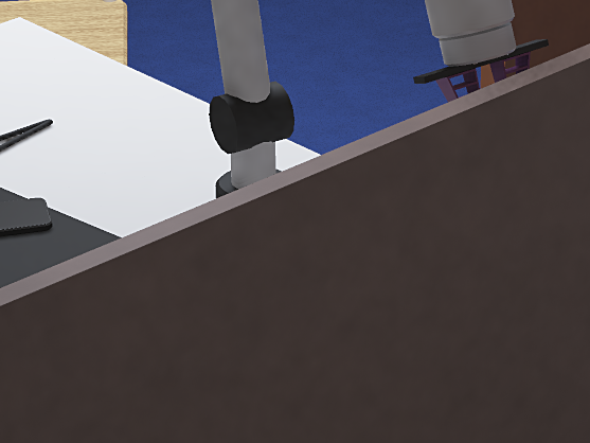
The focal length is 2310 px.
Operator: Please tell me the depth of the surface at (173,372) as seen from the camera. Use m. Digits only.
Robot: 1.66
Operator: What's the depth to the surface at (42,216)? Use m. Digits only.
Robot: 2.47
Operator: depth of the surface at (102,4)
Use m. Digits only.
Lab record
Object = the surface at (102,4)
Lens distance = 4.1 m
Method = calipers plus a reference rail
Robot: 4.1
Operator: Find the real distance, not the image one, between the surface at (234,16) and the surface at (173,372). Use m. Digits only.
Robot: 0.8
